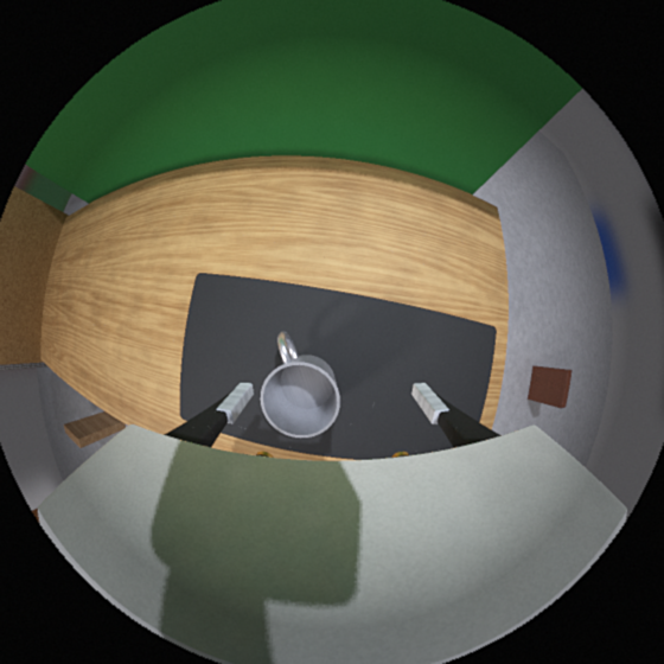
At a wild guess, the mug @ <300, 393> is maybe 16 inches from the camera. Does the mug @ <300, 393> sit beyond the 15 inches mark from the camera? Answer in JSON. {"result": false}
